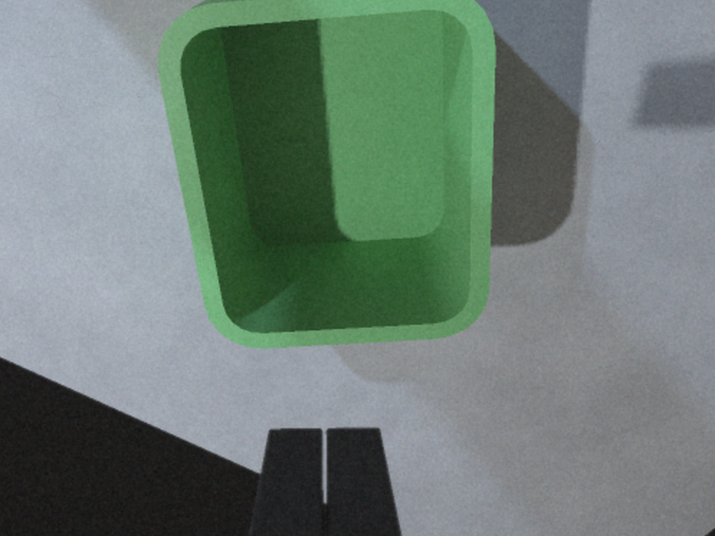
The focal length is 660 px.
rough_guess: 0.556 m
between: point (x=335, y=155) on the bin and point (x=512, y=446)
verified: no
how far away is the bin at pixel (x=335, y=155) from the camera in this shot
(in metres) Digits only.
0.292

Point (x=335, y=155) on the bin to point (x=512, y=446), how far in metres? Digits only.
0.198

